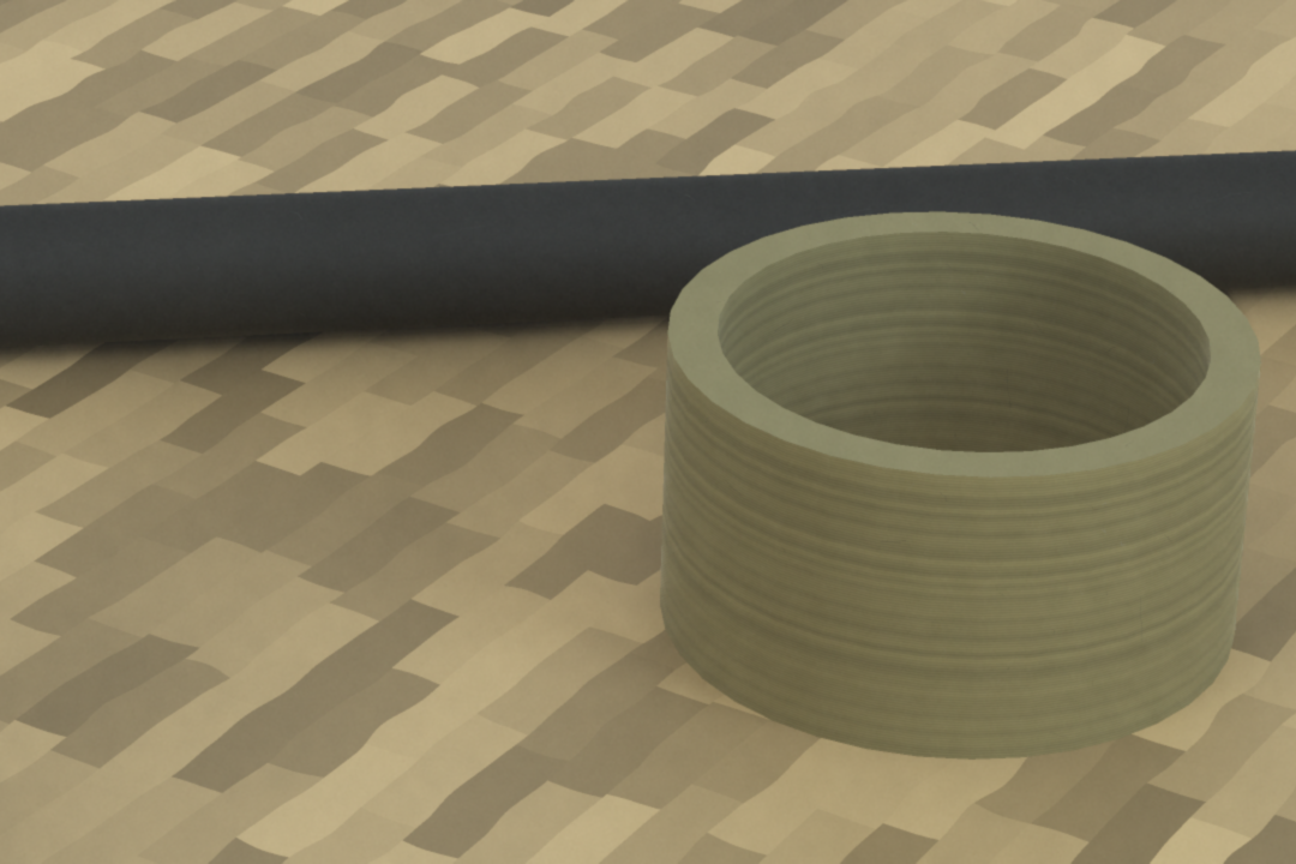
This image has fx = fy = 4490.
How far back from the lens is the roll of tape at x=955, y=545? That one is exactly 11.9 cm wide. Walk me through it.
Real size = 11.9 cm (given)
Edges: (664, 471), (1246, 500)
Size in the image = √((1246 − 664)² + (500 − 471)²) = 583 px
Distance from the camera = focal length × real size ÷ size in the image = 4490 × 11.9 ÷ 583 = 91.6 cm
